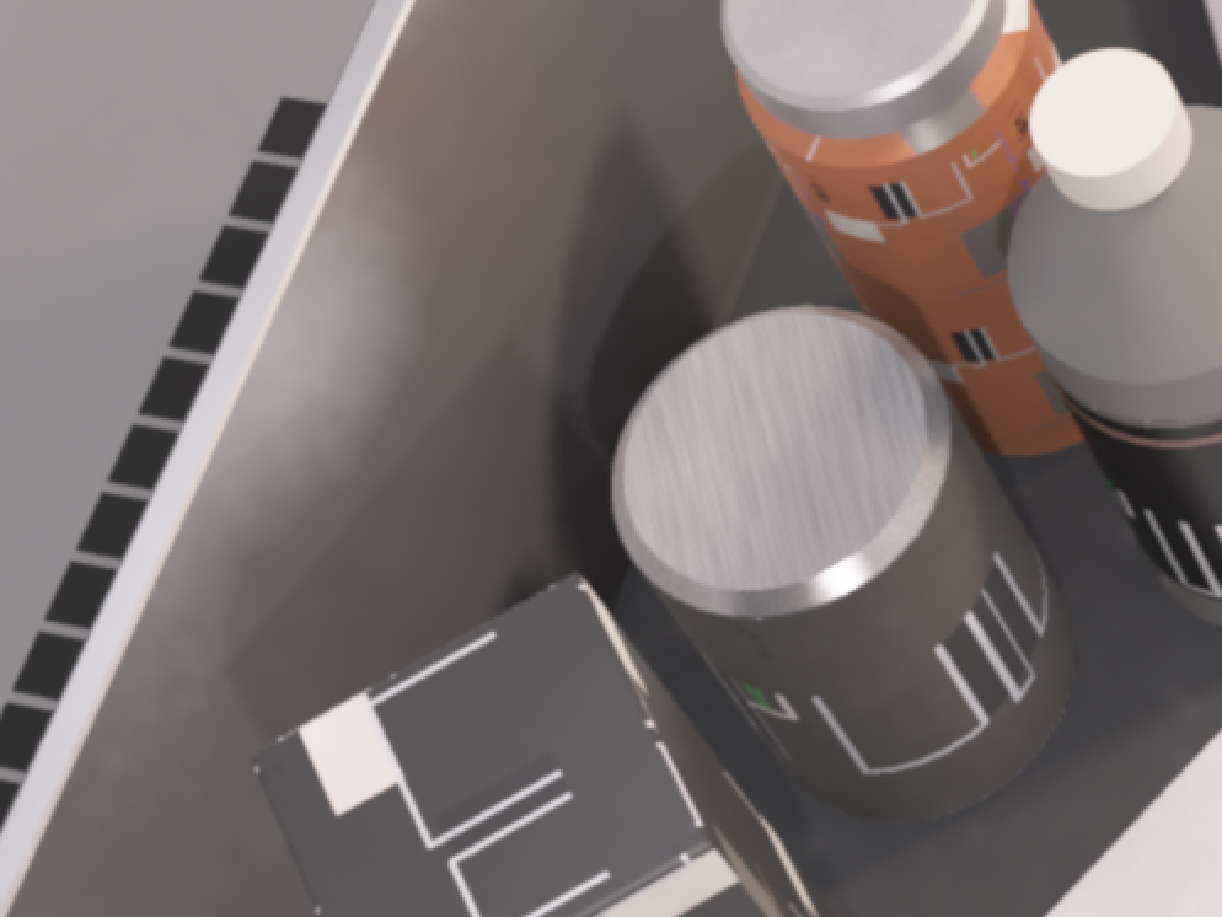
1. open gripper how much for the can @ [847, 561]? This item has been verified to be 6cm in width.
6cm
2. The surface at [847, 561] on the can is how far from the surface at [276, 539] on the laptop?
10cm
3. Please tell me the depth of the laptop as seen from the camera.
79cm
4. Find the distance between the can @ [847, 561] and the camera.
83cm
